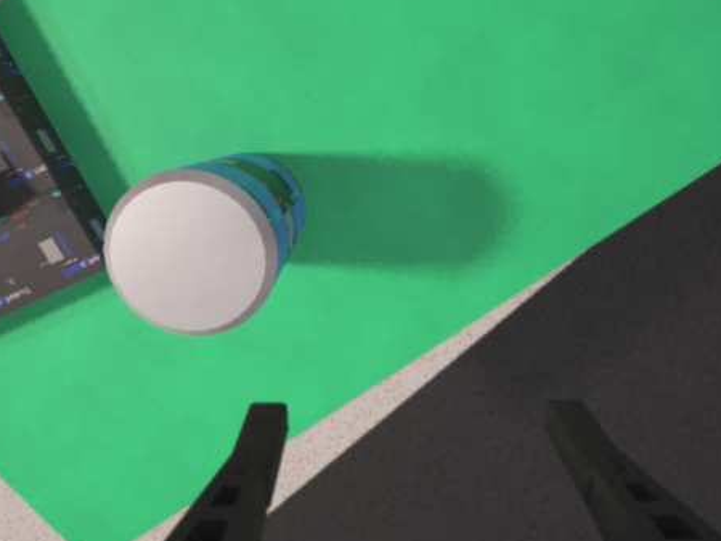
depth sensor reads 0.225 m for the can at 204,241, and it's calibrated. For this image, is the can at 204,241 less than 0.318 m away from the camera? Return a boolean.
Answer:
True
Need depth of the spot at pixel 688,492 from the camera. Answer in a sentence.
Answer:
The depth of the spot at pixel 688,492 is 1.562 m.
